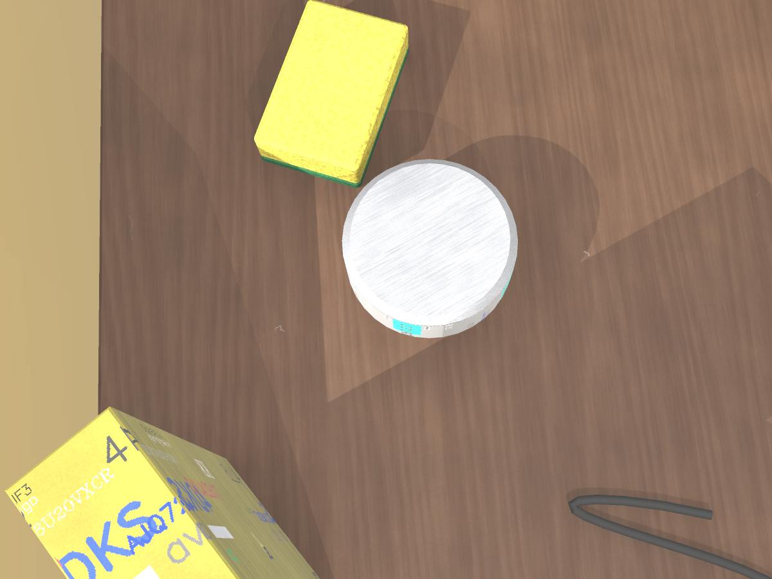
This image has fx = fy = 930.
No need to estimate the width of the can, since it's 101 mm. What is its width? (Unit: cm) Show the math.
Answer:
True size ≈ 10.1 cm (from the question)
There's nothing to calculate: the width is 10.1 cm.
